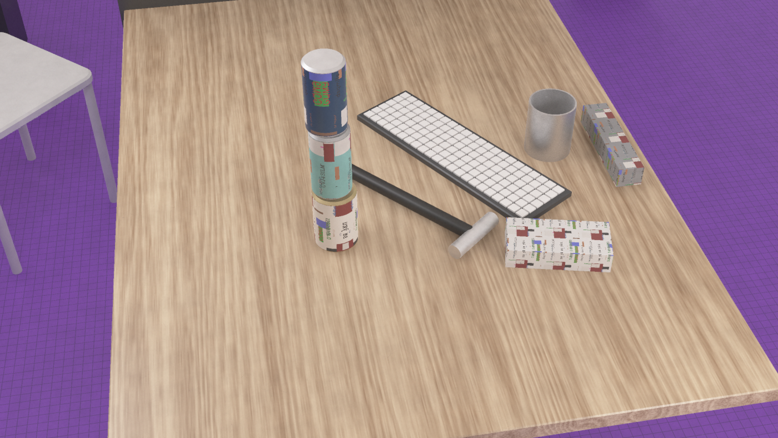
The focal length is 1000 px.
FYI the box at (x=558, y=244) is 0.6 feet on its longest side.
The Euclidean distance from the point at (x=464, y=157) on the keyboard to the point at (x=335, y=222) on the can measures 1.2 feet.
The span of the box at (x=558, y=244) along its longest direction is 0.6 feet.
